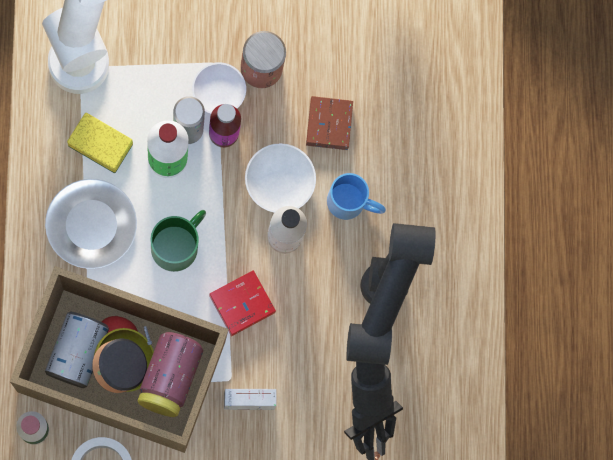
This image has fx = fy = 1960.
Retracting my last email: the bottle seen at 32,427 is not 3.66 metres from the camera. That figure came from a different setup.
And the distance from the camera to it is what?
Maybe 3.19 metres.

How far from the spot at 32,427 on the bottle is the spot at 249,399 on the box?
They're about 0.36 metres apart.

